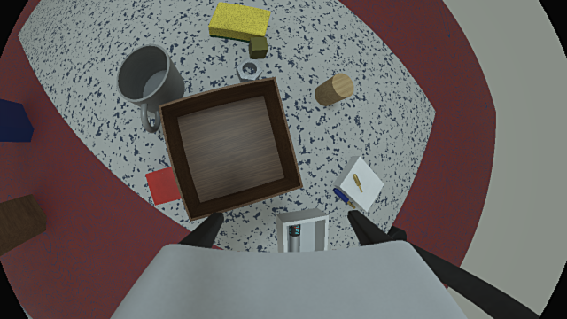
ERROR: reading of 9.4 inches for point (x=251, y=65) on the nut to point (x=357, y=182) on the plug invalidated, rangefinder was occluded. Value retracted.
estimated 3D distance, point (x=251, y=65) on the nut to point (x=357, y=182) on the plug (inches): 11.2
